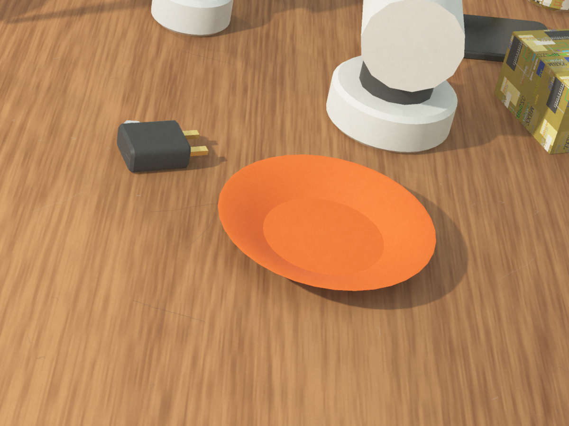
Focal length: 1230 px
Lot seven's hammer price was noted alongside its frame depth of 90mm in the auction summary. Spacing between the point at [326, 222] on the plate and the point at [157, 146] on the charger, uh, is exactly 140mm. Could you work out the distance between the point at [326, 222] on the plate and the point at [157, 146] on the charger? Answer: A string stretched from the point at [326, 222] on the plate to the point at [157, 146] on the charger would measure 140mm.
